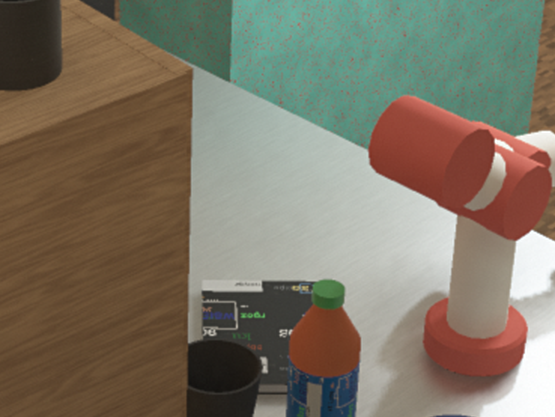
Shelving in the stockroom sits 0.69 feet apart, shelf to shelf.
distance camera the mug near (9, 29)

4.9 feet.

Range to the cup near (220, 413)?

6 feet.

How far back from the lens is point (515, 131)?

11.4 feet.

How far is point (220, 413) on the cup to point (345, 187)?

1.8 feet.

